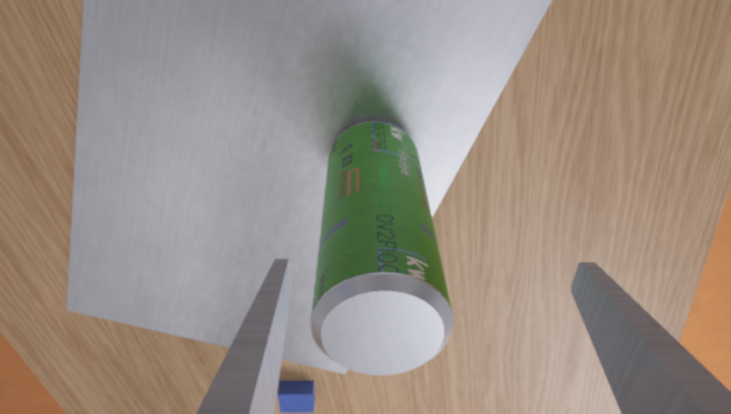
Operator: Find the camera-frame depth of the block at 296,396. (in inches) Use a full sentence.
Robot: The camera sees the block at 296,396 at a depth of 15.6 inches.
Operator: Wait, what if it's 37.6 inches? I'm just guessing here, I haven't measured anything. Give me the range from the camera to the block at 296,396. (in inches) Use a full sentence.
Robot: The camera is separated from the block at 296,396 by 15.6 inches.
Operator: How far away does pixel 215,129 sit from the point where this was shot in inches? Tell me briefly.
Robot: Pixel 215,129 sits 10.9 inches from the camera.
